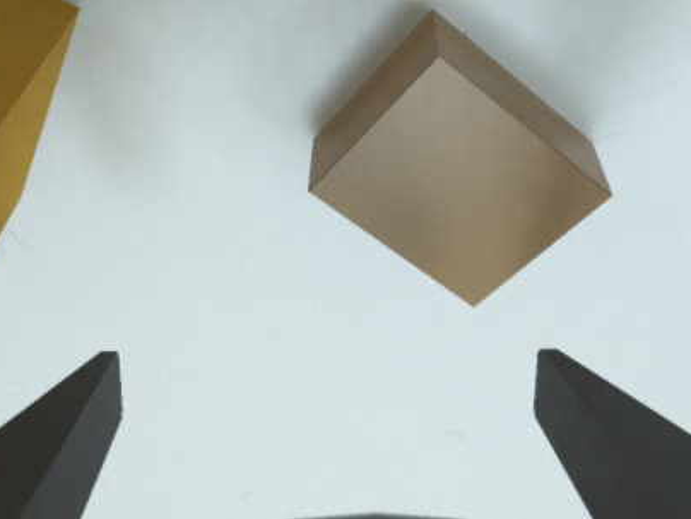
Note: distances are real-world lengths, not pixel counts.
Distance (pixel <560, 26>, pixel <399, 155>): 4 centimetres
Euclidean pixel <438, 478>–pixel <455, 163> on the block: 13 centimetres
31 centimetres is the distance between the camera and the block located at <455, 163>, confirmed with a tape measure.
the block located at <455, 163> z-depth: 31 centimetres
